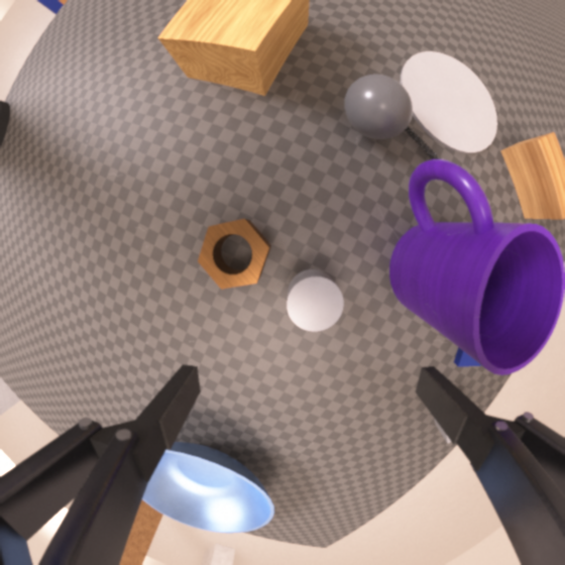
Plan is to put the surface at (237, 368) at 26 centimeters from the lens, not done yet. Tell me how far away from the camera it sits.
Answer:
18.9 centimeters.
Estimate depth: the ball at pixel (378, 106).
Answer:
11.3 centimeters.
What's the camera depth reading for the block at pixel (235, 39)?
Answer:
9.5 centimeters.
